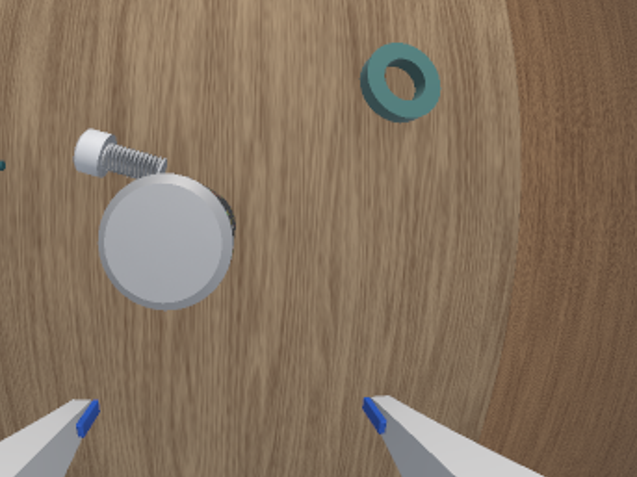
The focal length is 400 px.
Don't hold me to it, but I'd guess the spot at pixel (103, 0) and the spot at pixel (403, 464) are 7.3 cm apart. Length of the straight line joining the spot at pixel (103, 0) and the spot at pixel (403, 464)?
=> ~33.8 cm
